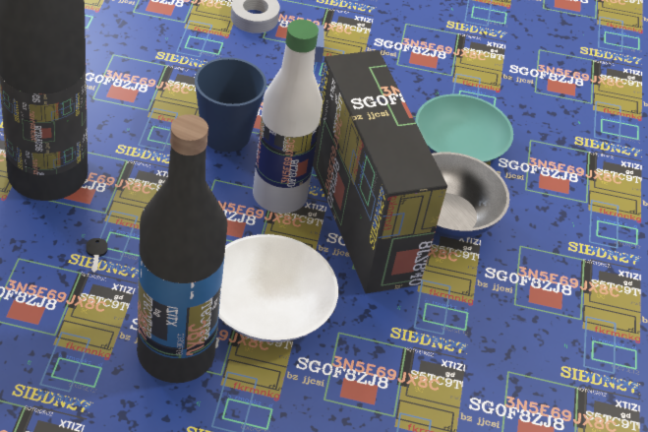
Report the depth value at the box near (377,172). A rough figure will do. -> 120 cm
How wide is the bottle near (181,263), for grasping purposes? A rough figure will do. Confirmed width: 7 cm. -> 7 cm
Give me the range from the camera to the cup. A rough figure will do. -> 138 cm
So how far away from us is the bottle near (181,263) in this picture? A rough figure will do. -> 104 cm
